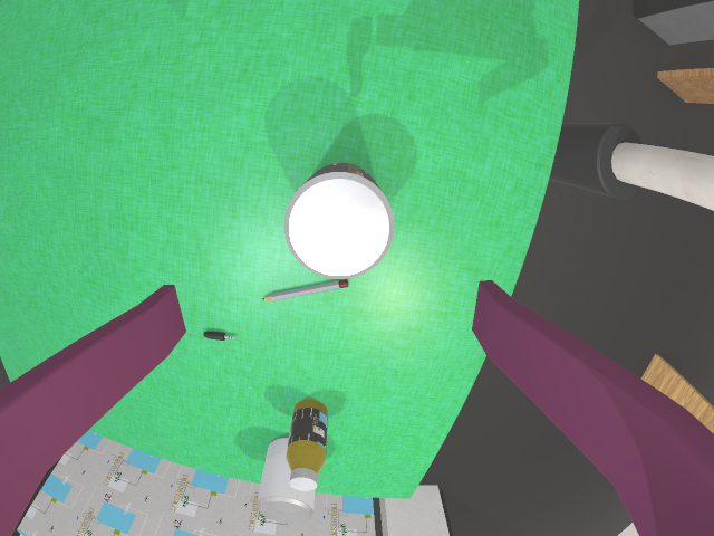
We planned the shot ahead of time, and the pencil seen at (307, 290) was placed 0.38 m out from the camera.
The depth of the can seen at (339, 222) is 0.239 m.
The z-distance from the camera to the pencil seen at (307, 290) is 0.38 m.
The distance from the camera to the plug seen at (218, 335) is 0.398 m.
